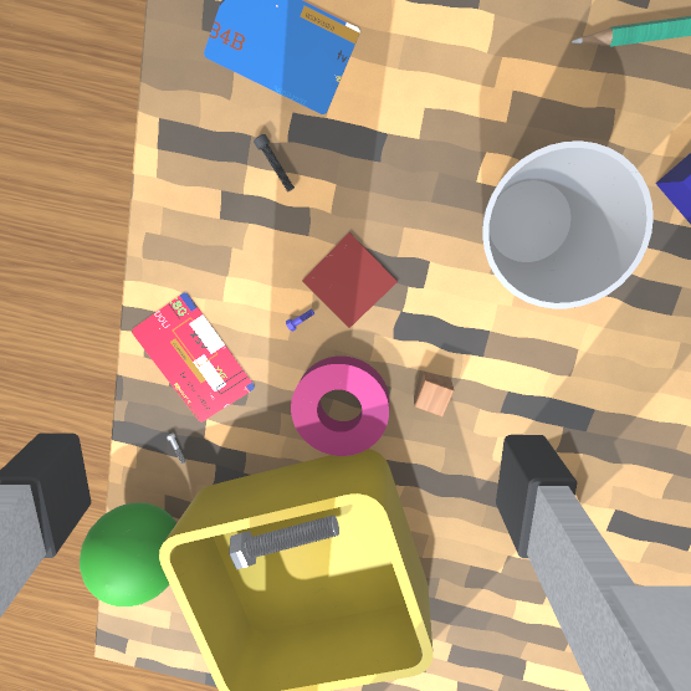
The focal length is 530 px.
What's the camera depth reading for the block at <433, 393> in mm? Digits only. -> 359
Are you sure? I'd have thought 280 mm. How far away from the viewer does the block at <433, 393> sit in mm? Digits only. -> 359
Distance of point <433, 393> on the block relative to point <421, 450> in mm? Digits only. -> 57
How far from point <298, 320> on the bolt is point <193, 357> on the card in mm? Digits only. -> 87
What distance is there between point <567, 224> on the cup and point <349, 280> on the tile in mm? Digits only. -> 144
